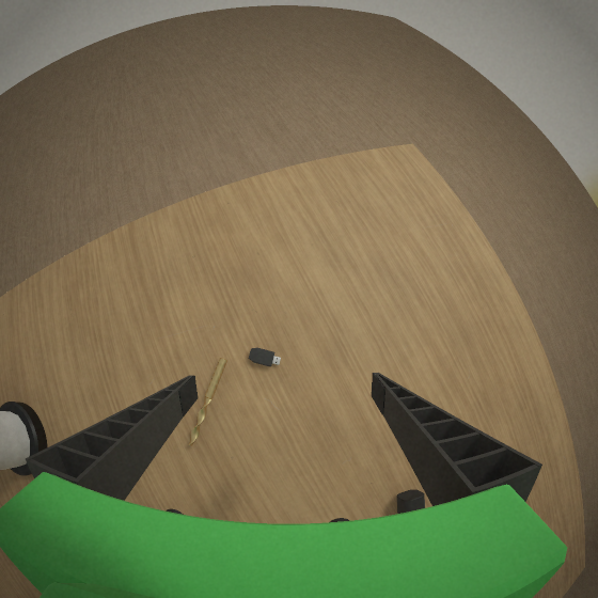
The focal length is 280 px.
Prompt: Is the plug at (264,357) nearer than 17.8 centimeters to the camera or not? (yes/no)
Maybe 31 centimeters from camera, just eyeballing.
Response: no

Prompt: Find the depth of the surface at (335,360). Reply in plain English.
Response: About 28.3 centimeters.

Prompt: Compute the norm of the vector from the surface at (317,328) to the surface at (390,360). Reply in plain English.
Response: approx 8.7 centimeters

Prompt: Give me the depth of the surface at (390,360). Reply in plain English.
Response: 29 centimeters.

